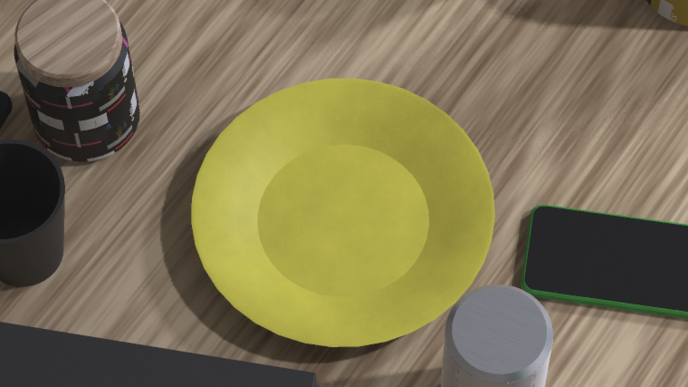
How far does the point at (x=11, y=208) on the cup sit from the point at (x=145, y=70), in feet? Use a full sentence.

The straight-line distance between the point at (x=11, y=208) on the cup and the point at (x=145, y=70) is 0.5 ft.

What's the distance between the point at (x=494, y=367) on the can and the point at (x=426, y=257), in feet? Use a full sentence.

Going straight from the point at (x=494, y=367) on the can to the point at (x=426, y=257) covers 0.6 ft.

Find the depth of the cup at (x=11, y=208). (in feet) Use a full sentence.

The z-distance from the camera to the cup at (x=11, y=208) is 4.8 ft.

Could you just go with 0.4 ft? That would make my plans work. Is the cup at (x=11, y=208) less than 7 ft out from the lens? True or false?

True

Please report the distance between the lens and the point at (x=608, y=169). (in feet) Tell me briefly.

The depth of the point at (x=608, y=169) is 4.9 ft.

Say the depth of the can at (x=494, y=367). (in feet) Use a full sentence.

The distance between the lens and the can at (x=494, y=367) is 4.2 ft.

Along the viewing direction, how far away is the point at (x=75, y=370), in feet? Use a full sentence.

Seen from the camera, the point at (x=75, y=370) lies at a depth of 4.4 ft.

